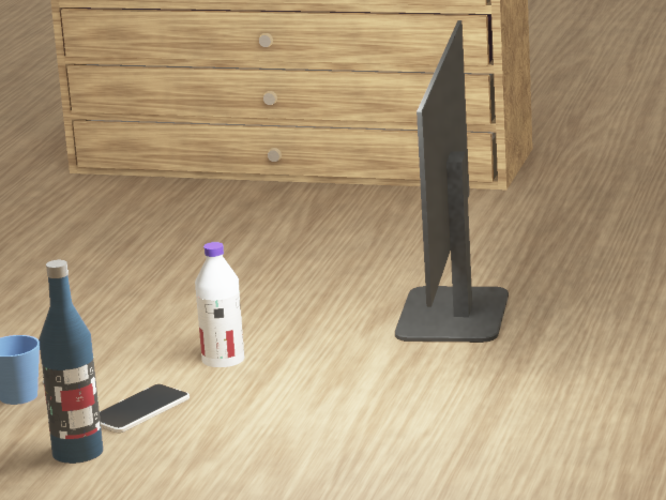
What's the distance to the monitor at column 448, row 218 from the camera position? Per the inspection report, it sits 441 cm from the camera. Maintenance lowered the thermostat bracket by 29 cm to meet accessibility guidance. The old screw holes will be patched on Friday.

441 cm.

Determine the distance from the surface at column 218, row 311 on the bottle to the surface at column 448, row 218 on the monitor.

About 49 cm.

